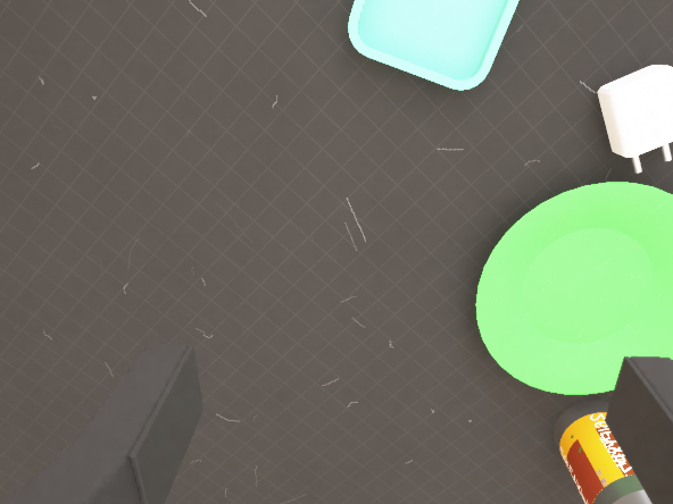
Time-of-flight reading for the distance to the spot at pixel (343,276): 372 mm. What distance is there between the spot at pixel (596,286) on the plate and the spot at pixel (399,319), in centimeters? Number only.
14.6

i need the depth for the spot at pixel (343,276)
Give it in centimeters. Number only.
37.2

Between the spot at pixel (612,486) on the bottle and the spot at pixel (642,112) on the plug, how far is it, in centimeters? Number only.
24.6

